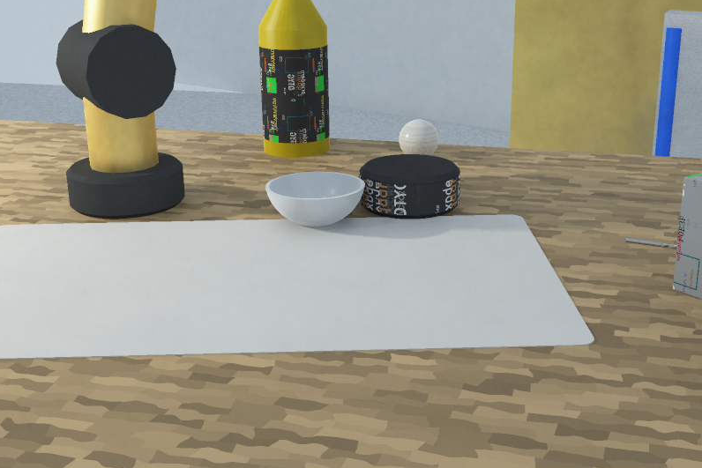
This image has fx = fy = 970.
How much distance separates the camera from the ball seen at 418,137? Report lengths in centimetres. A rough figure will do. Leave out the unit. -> 95
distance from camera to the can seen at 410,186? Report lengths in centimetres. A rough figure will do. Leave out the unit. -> 78
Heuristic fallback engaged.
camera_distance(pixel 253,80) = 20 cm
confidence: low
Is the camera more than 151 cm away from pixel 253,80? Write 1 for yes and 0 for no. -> 1
